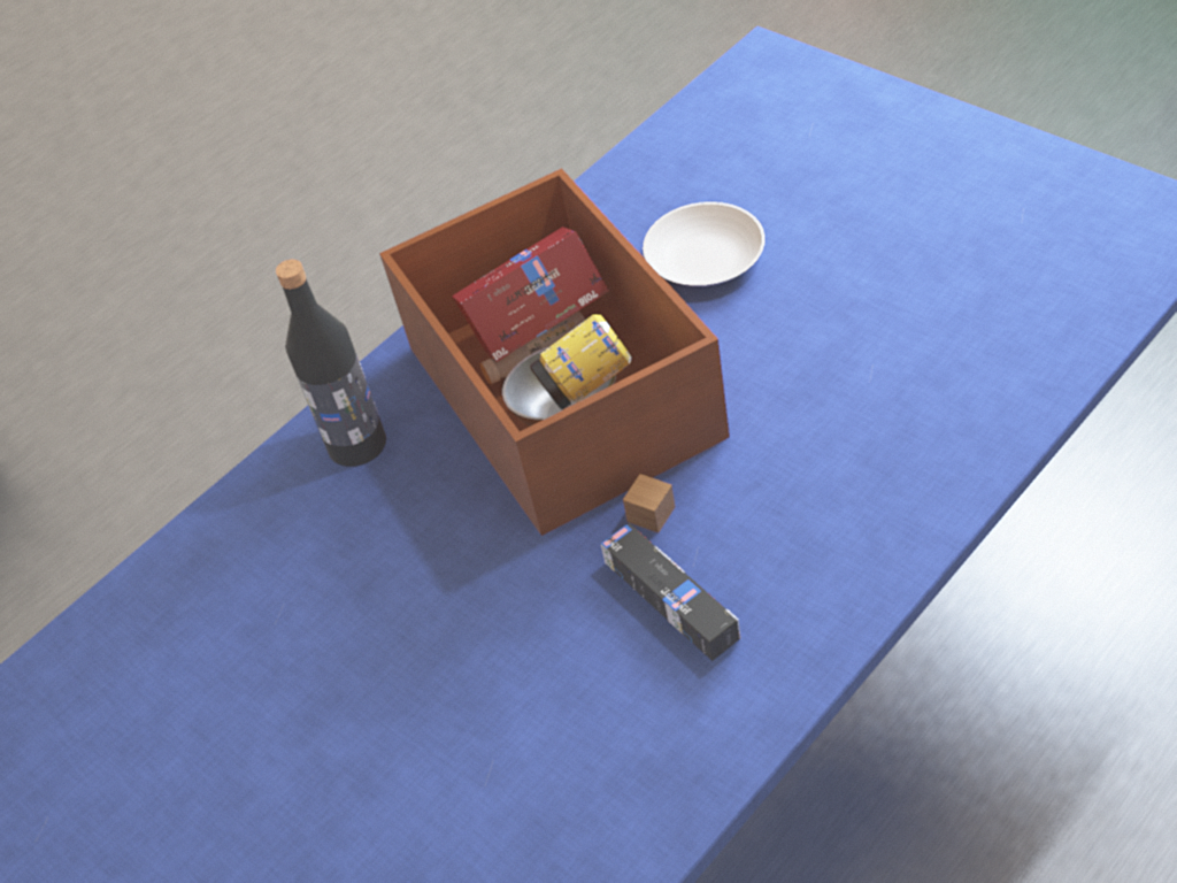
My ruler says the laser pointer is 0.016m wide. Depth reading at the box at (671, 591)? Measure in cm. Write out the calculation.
Physical size ≈ 5.0 cm
Endpoints: (655, 607), (686, 573)
Apparent size = √((686 − 655)² + (607 − 573)²) = 46 px
Focal length ≈ 1580 px
Distance from the camera = focal length × physical size ÷ apparent size = 1580 × 5.0 ÷ 46 = 171.7 cm
